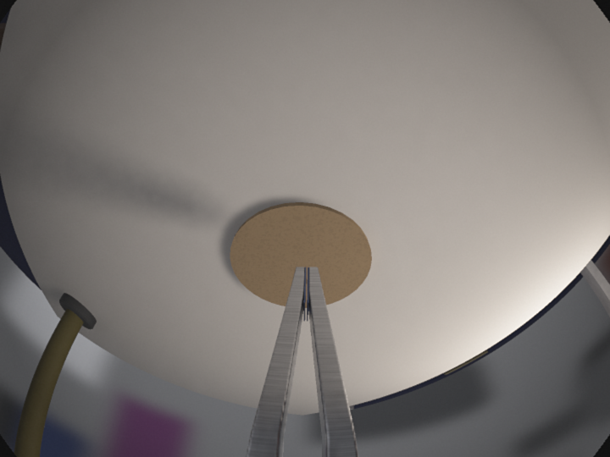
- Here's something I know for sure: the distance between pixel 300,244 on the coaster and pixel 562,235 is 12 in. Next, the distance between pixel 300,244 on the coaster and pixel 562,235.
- Straight line: 12 in.
